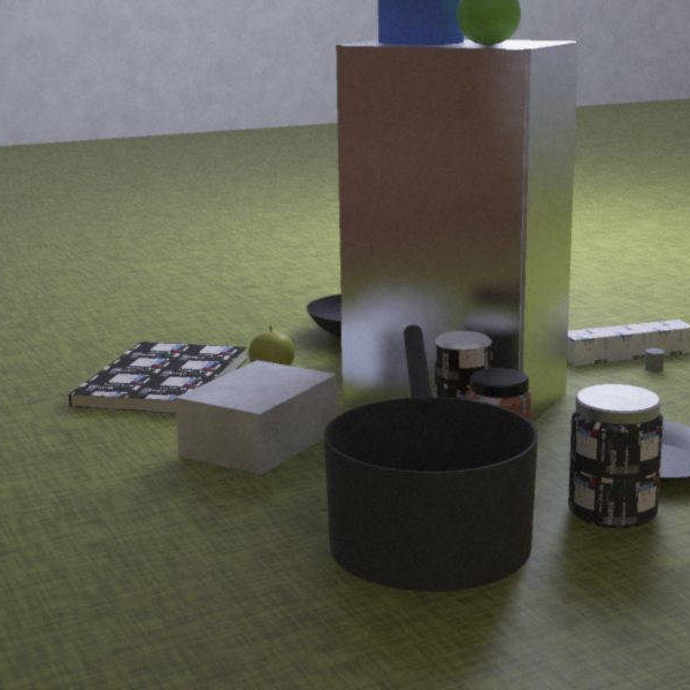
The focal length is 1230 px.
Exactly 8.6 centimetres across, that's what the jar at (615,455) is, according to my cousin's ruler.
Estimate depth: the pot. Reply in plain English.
It's 106.5 centimetres away.

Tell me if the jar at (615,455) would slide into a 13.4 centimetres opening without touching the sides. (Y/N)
Y

